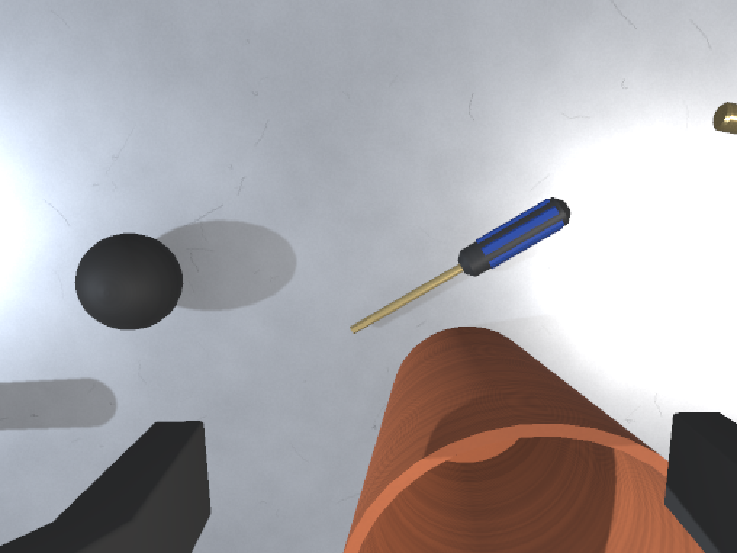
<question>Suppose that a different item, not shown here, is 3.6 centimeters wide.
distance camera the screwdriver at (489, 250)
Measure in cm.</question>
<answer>20.8</answer>
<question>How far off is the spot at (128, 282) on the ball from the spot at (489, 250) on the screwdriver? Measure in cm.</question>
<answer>13.1</answer>
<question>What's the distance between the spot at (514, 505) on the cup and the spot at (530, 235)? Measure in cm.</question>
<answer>10.3</answer>
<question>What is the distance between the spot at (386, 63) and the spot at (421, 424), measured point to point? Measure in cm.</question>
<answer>13.9</answer>
